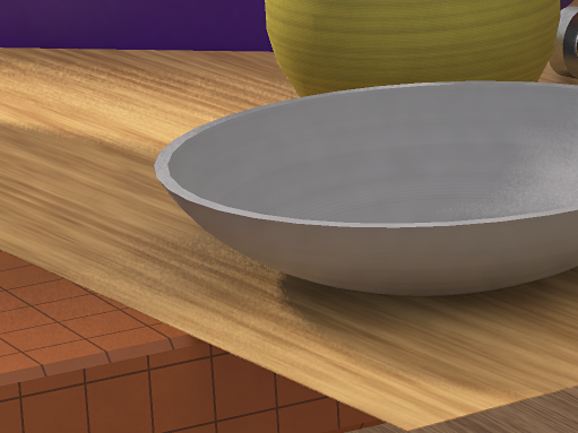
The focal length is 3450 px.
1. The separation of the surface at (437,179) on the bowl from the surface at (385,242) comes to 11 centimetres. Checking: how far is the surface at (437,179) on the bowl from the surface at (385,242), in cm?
I'll go with the given 11 centimetres.
